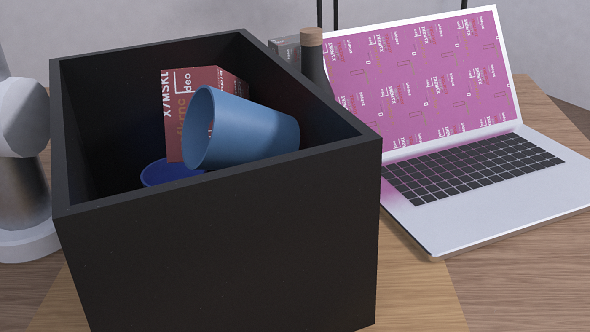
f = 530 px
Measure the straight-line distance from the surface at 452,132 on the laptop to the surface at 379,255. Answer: ~315 mm
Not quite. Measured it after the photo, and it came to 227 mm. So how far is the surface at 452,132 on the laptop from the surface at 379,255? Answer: Based on your figure, 227 mm.
